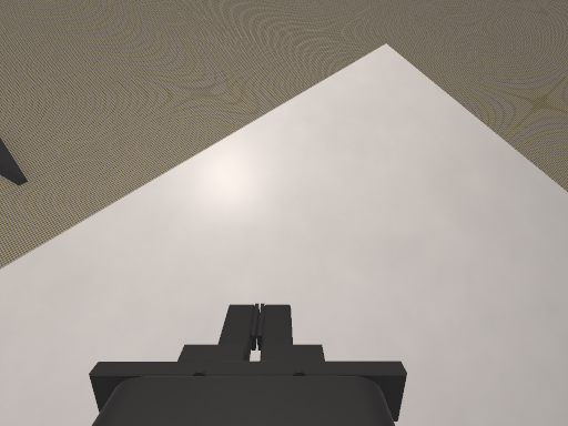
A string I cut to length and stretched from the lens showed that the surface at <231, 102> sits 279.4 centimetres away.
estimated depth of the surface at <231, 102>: 279.4 centimetres.
